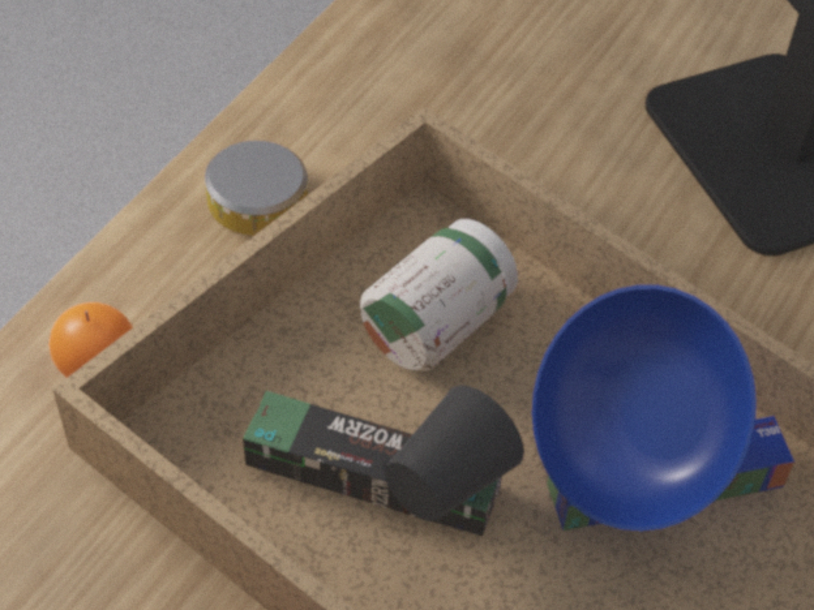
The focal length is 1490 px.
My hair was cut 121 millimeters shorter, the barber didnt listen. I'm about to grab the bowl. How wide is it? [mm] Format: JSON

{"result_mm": 167}

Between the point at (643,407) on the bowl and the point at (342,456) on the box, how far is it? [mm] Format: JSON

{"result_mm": 224}

